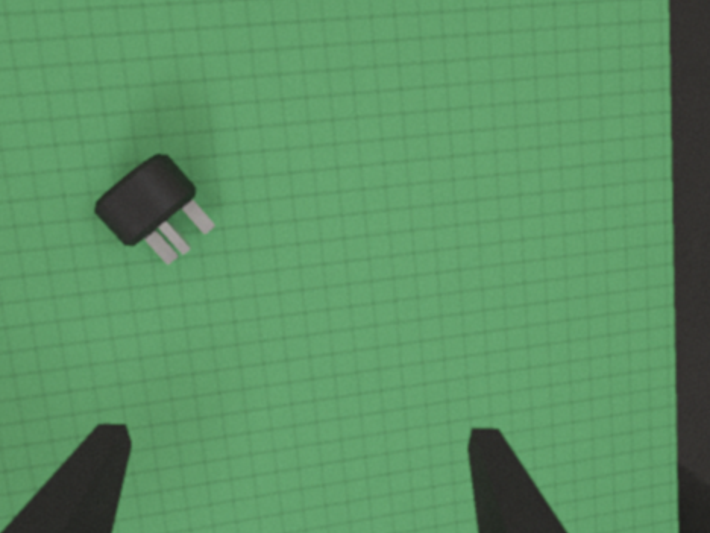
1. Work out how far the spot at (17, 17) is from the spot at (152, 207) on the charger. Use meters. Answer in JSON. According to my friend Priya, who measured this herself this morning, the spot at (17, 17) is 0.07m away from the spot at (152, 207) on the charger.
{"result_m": 0.07}
